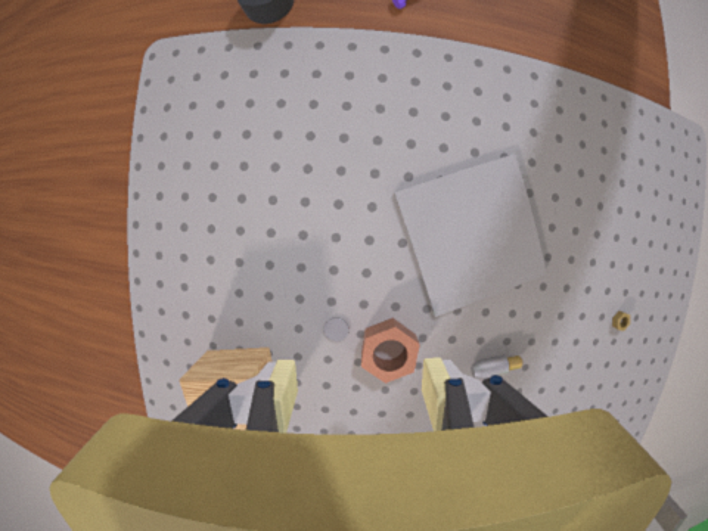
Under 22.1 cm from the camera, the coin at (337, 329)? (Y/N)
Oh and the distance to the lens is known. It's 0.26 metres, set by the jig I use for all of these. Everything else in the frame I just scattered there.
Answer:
N
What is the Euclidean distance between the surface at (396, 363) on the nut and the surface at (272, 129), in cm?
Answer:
19.3
